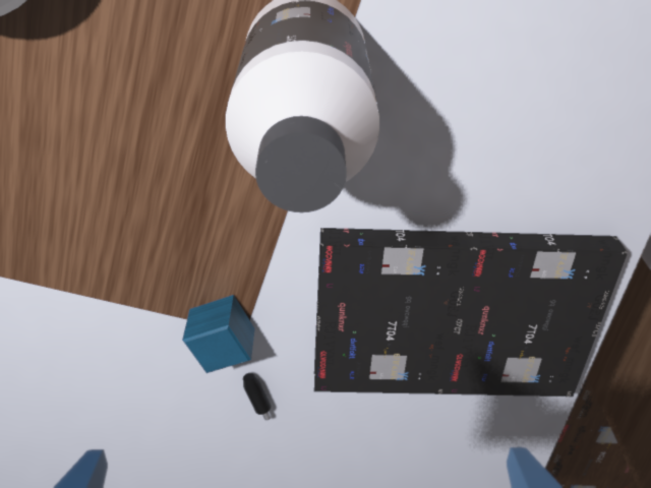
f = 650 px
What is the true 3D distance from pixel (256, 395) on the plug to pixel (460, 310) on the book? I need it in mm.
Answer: 147 mm
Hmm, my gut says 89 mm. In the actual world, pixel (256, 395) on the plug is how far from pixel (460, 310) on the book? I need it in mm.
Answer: 147 mm
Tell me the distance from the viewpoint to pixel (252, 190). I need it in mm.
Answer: 353 mm
